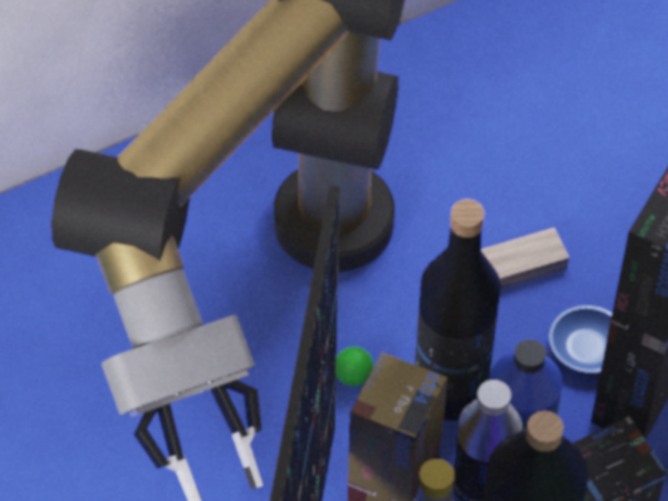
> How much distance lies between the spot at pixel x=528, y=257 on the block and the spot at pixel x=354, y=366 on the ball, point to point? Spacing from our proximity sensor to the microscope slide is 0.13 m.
0.23 m
